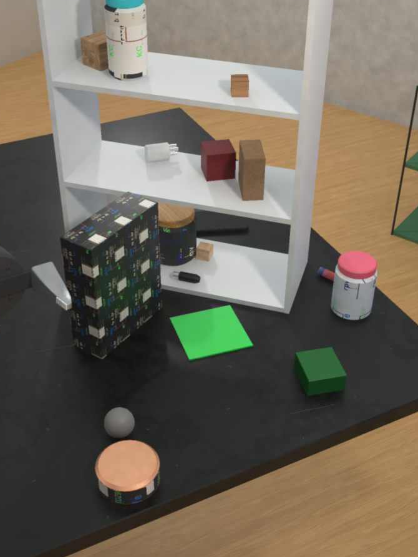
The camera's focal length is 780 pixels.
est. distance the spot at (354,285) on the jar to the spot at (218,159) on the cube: 30 cm.
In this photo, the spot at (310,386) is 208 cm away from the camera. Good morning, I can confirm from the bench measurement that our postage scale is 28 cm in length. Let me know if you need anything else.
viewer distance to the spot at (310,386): 208 cm.
